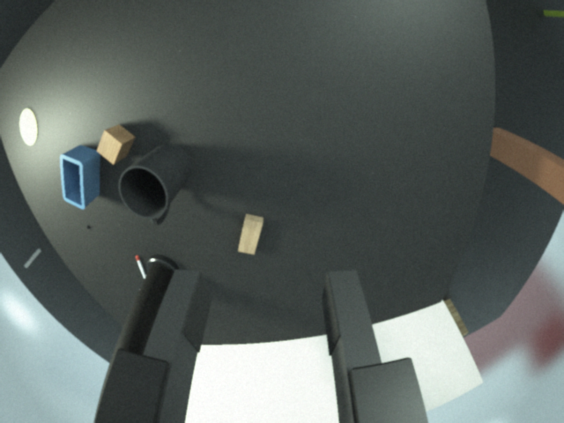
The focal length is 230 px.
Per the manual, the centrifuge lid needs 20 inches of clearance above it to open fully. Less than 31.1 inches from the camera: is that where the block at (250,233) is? Yes
